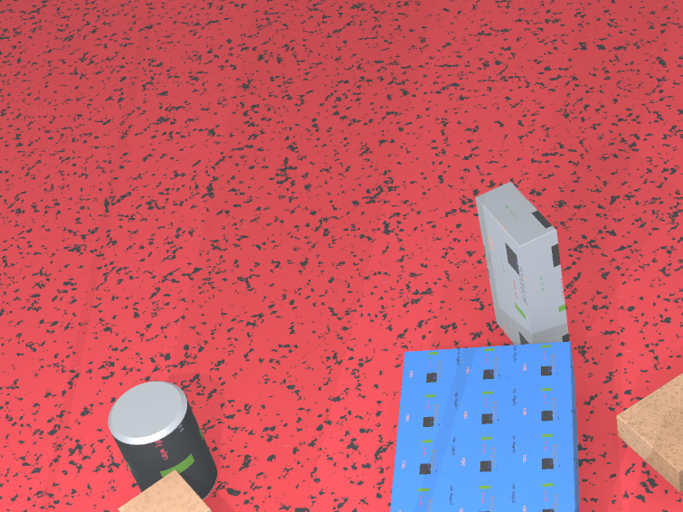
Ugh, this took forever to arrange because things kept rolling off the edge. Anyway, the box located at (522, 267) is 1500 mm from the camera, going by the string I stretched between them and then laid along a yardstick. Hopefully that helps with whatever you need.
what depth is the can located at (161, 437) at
1485 mm
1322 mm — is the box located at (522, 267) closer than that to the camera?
nope
